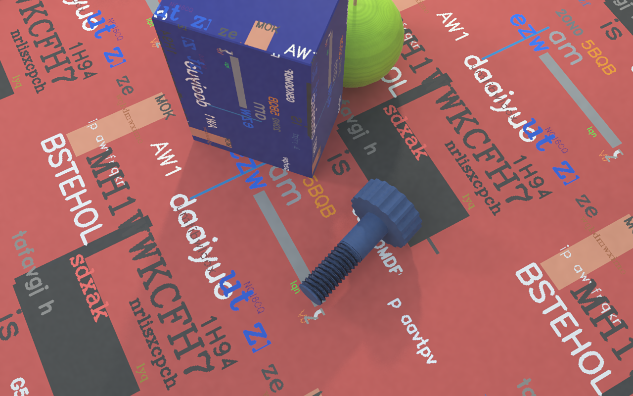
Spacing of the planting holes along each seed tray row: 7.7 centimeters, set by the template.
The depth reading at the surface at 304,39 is 37 centimeters.
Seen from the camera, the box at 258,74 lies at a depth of 39 centimeters.
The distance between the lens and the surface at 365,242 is 44 centimeters.
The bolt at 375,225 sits 45 centimeters from the camera.
